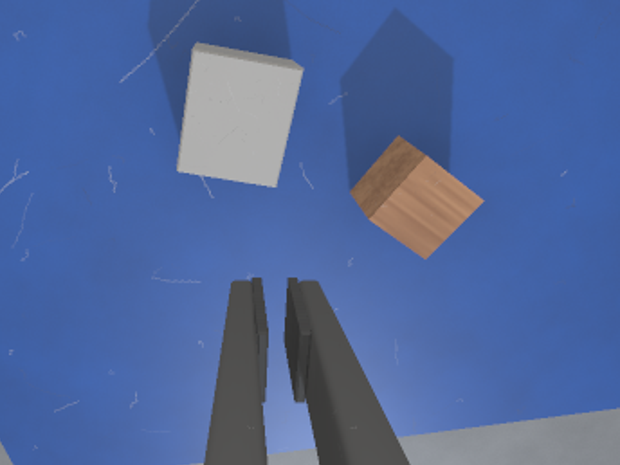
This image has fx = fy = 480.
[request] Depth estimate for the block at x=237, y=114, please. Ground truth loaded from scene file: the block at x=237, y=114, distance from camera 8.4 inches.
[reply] 8.4 inches
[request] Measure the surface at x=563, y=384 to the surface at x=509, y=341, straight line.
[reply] 2.4 inches
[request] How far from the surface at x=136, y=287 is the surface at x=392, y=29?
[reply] 8 inches
